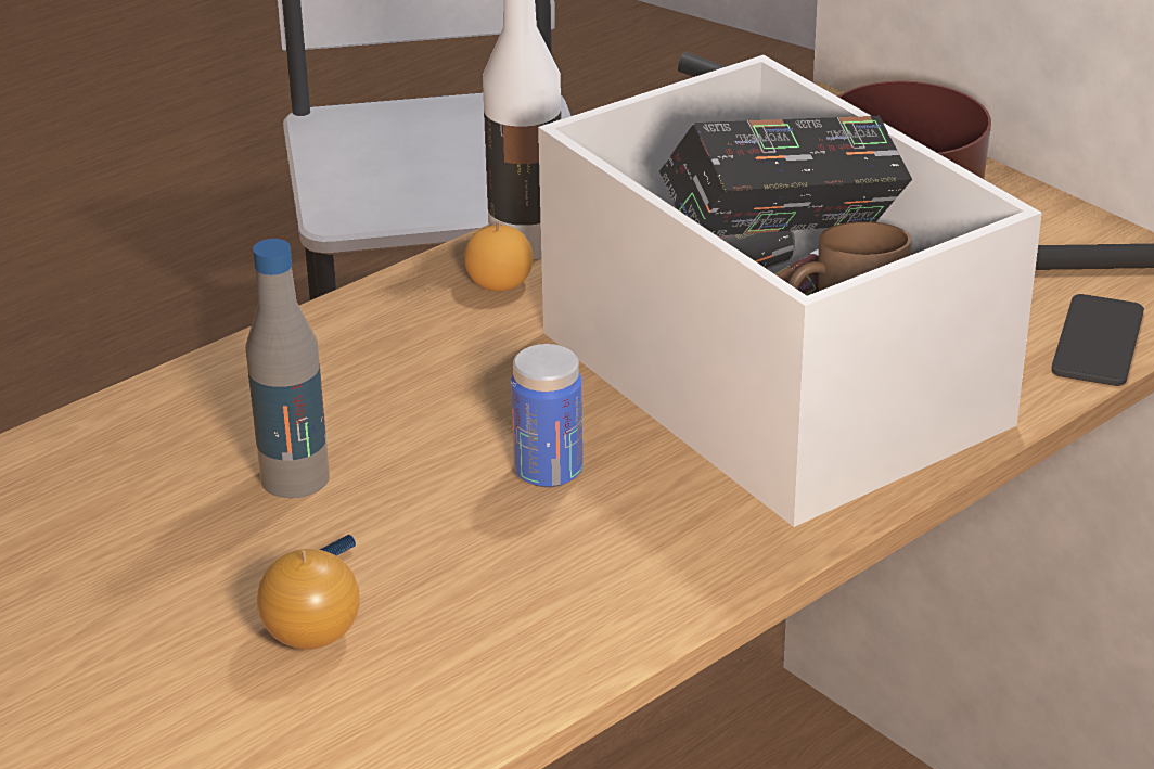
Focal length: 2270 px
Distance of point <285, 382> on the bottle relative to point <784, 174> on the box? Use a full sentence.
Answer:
In the real scene, point <784, 174> on the box and point <285, 382> on the bottle are separated by 0.46 m, point to point.
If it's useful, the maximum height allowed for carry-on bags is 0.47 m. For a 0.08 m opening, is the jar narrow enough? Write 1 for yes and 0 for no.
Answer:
1
